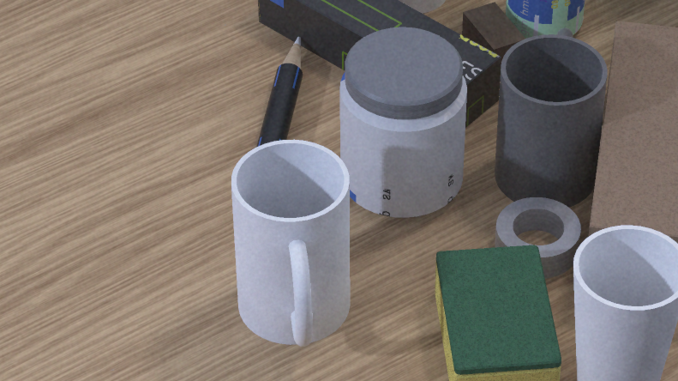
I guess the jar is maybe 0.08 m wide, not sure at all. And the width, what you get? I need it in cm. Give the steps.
Depth ~ 140.9 cm
Endpoints: (340, 122), (465, 122)
Span in the image = 465 - 340 = 125 px
Focal length ~ 2300 px
Physical span = depth * span in the image / focal length = 140.9 * 125 / 2300 = 7.7 cm
